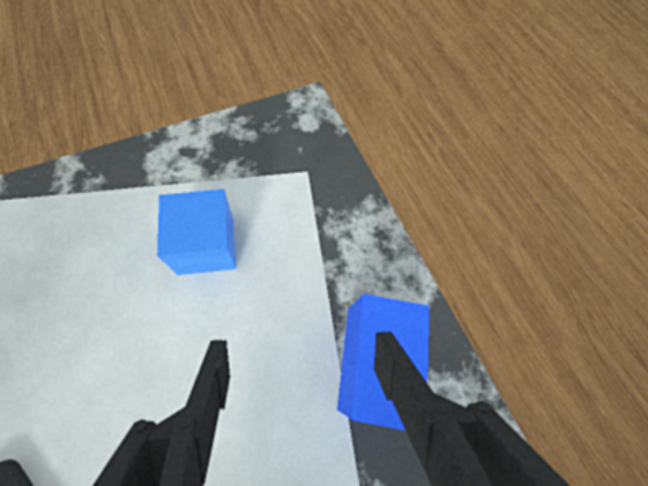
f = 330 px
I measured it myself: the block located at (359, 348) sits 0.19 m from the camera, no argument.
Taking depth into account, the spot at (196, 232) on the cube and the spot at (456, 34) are 1.8 m apart.
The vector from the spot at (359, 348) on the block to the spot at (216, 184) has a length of 0.18 m.
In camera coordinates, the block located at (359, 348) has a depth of 0.19 m.
